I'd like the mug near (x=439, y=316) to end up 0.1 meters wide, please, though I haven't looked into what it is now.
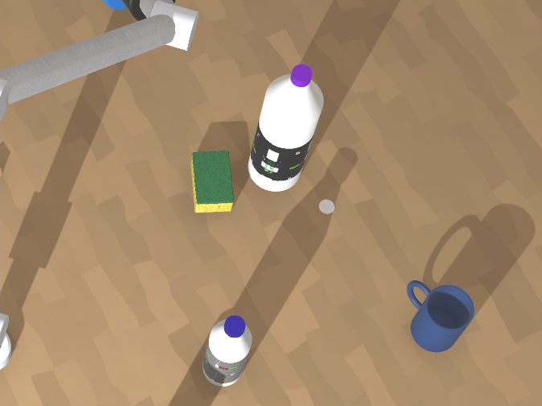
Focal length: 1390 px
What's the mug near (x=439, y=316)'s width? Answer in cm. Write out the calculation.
Depth ~ 212.4 cm
Endpoints: (414, 316), (473, 316)
Apparent span = 473 - 414 = 59 px
Physical span = depth * apparent span / focal length = 212.4 * 59 / 1390 = 9.0 cm
